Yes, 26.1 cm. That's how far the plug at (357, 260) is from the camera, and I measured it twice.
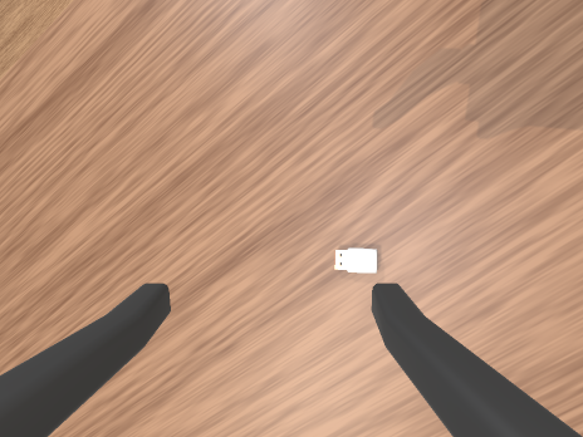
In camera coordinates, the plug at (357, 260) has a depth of 26.1 cm.
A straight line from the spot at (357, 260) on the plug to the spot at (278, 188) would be 8.3 cm long.
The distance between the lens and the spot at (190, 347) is 31.1 cm.
